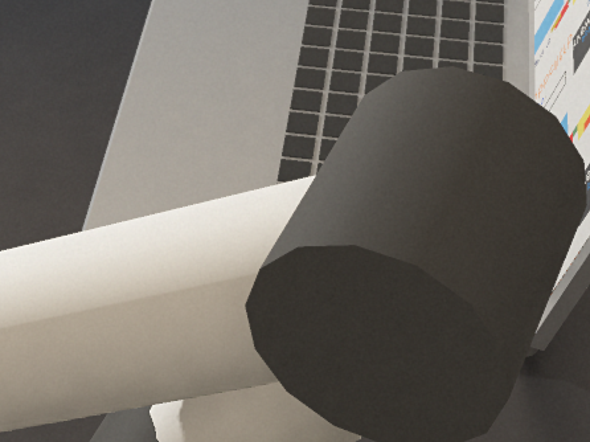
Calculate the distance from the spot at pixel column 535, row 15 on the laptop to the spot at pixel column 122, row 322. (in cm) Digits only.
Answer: 51.3
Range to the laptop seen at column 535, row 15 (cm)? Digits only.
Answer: 89.7
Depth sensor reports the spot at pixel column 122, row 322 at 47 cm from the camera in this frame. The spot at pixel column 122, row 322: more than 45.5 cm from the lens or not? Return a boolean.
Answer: True
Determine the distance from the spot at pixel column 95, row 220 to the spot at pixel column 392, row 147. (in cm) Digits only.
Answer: 40.8
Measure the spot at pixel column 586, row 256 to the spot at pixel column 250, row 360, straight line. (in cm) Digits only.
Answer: 31.5
